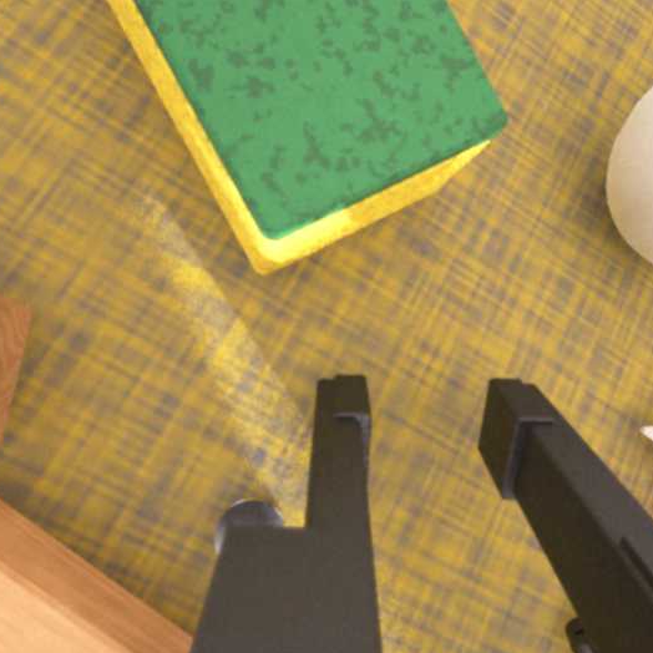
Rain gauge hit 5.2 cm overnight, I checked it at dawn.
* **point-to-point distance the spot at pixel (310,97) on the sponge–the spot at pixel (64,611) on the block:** 11.3 cm
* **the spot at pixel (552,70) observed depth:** 14.7 cm
